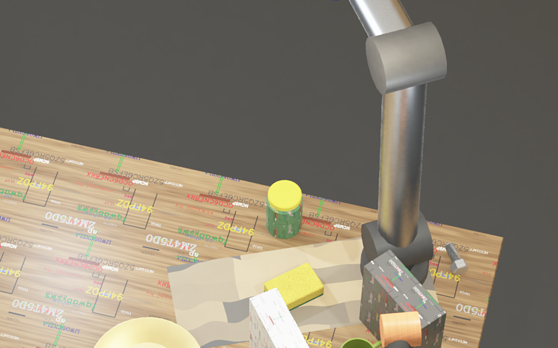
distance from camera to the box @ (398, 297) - 4.01 meters
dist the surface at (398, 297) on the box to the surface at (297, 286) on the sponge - 0.29 meters
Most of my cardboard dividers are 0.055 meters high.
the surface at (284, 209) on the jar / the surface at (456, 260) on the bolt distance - 0.37 meters
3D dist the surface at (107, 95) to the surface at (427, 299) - 1.64 meters
